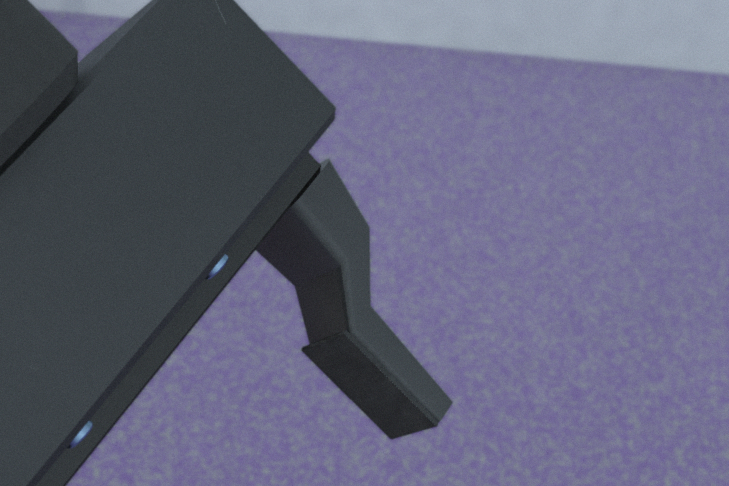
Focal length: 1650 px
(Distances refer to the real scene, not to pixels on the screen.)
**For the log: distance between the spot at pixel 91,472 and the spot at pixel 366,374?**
152.1 centimeters

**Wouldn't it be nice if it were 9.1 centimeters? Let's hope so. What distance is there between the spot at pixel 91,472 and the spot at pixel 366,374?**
152.1 centimeters

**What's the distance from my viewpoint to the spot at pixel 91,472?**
175.3 centimeters

